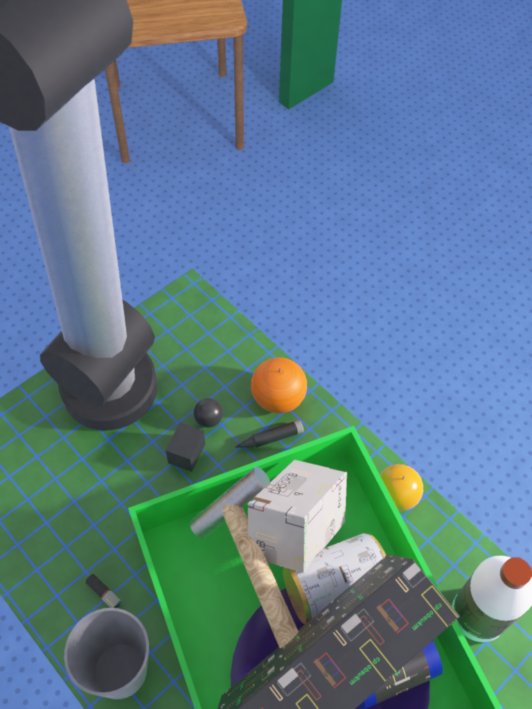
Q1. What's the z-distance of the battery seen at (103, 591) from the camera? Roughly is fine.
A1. 0.96 metres

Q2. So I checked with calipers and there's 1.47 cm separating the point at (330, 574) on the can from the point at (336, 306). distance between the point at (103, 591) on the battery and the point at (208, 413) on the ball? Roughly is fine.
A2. 0.26 metres

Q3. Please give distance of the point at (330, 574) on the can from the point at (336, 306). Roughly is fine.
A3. About 1.47 metres, going by the photo. Is 1.47 cm a typo?

